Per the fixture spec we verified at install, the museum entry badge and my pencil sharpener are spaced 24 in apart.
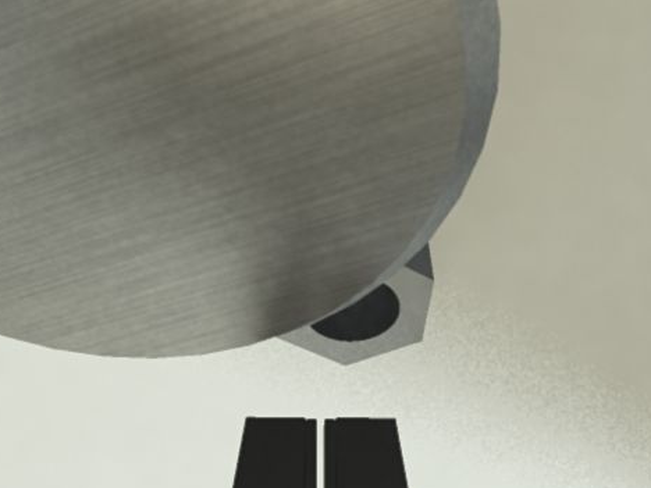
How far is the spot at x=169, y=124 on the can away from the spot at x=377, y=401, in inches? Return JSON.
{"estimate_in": 4.1}
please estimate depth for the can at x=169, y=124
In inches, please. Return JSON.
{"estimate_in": 3.3}
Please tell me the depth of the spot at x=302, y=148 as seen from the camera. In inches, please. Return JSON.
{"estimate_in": 3.4}
